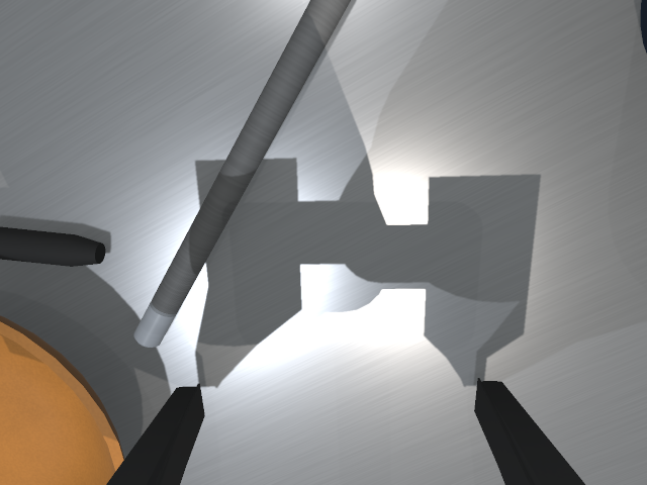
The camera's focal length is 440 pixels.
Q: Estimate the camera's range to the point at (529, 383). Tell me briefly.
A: Estimated at 0.13 m.
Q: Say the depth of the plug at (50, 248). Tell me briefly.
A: I'd estimate 0.112 m.
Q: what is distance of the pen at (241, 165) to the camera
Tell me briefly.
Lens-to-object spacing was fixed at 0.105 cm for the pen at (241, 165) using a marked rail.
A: It looks closer to 0.105 m, so I'd double-check that 0.105 cm.
